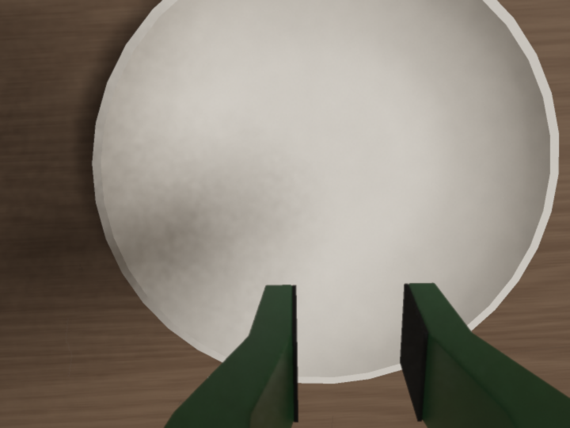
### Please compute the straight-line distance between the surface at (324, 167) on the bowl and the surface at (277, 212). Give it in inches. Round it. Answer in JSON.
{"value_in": 1}

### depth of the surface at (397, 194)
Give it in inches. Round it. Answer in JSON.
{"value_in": 9}

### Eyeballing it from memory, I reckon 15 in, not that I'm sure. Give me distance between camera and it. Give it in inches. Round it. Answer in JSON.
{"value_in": 9}

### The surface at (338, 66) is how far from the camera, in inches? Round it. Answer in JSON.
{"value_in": 9}

